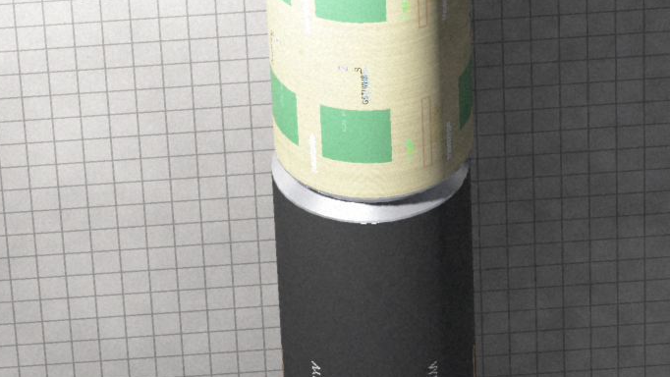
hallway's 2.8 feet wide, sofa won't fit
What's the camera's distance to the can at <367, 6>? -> I'd say 5.4 feet.
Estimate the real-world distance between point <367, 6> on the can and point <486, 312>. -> Approximately 0.8 feet.
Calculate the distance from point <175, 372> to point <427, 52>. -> Straight line: 0.8 feet.
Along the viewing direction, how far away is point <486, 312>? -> About 6.1 feet from the camera.
